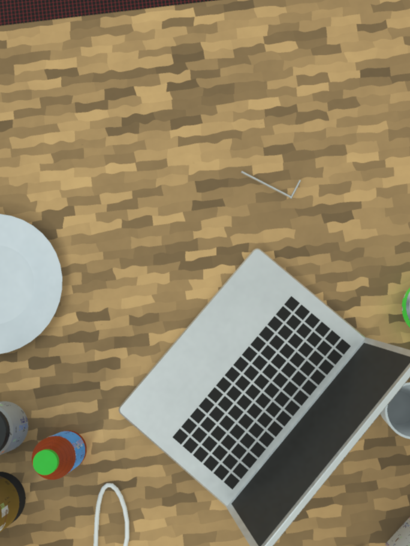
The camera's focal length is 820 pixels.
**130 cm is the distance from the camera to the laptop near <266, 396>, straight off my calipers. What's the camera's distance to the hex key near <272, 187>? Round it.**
135 cm

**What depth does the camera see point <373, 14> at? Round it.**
139 cm

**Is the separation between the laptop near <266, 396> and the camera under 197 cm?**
yes

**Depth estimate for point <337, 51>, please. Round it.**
138 cm

